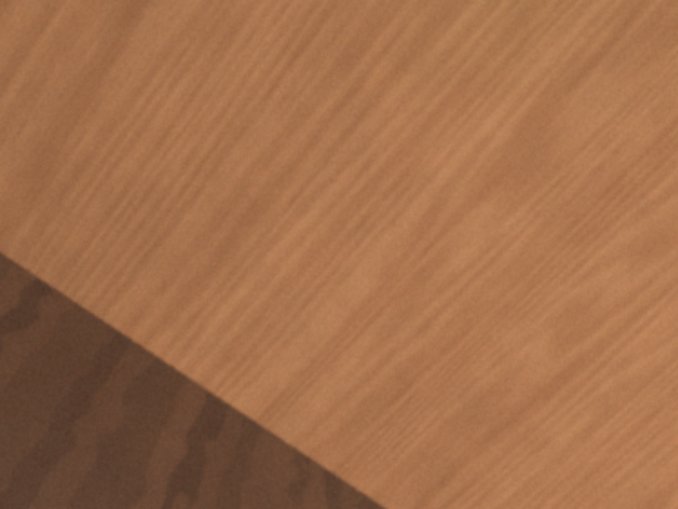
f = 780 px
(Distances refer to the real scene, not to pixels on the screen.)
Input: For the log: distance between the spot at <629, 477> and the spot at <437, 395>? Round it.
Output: 5 in
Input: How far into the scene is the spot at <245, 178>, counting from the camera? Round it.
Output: 15 in
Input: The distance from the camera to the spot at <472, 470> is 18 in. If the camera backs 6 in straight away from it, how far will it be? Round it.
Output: 24 in
